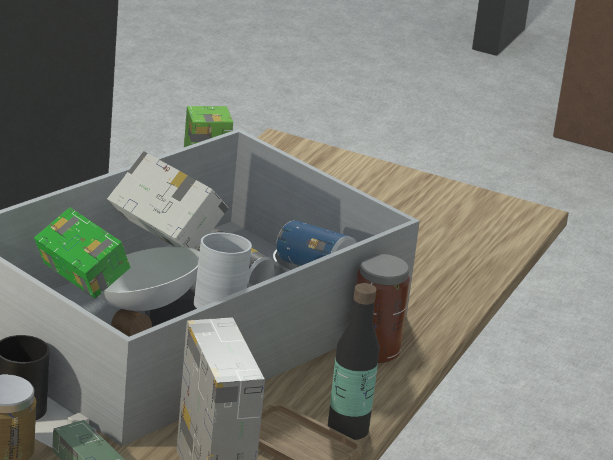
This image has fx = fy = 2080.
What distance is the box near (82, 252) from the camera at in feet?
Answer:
Maybe 9.9 ft.
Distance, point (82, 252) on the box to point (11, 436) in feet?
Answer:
I get 1.1 ft.
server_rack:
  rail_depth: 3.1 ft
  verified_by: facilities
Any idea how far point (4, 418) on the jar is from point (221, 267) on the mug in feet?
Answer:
I get 1.3 ft.
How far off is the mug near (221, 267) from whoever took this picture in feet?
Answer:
9.7 ft.
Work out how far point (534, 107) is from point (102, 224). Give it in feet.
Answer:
9.6 ft or so.
